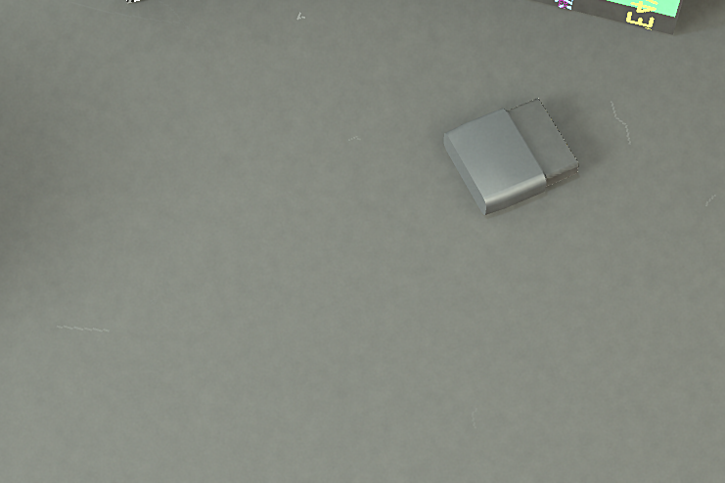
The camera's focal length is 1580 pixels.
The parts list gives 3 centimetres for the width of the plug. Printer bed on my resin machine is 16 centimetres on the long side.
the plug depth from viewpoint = 43 centimetres
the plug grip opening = 3 centimetres
